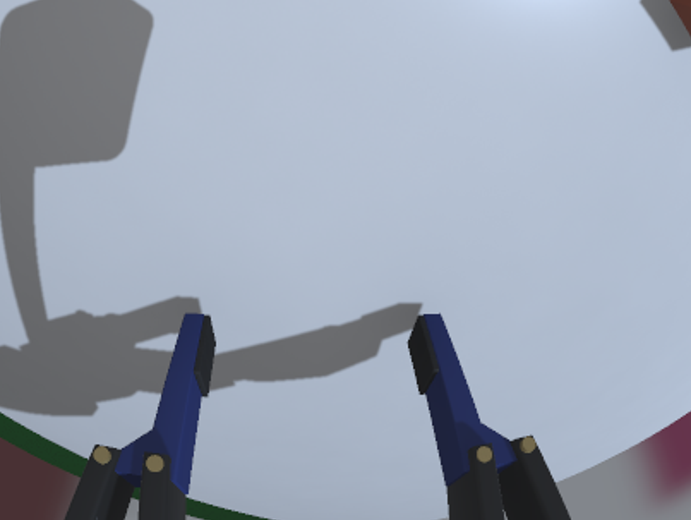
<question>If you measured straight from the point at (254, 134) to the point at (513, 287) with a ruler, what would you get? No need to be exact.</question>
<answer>Looks like 0.11 metres.</answer>
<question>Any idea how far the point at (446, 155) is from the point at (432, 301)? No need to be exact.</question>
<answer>About 0.06 metres, straight-line.</answer>
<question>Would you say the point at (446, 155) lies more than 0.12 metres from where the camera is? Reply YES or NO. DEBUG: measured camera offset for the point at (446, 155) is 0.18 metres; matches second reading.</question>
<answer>YES</answer>
